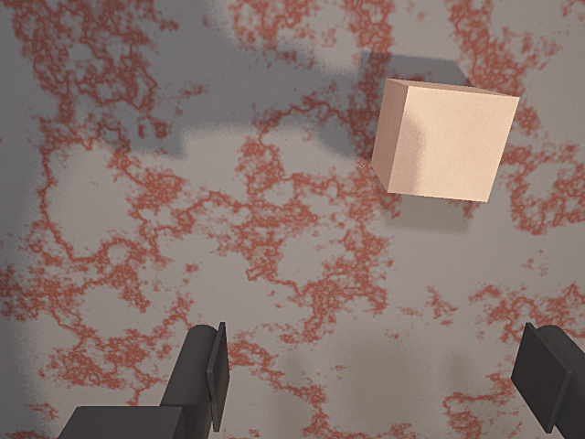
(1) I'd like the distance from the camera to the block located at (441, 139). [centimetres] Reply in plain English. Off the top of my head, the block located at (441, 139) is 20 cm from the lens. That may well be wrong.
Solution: About 15.2 cm.
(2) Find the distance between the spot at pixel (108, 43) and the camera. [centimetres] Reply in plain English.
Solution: Maybe 17.8 cm.
